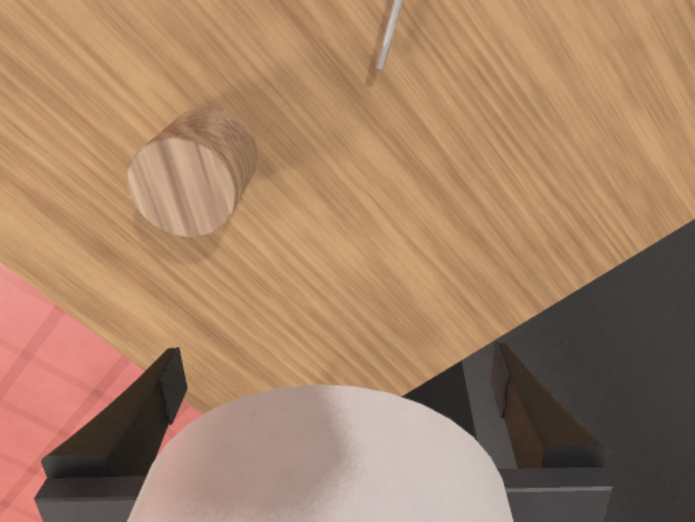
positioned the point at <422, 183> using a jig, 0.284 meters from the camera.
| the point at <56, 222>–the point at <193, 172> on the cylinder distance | 0.118 meters |
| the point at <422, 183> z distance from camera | 0.284 meters |
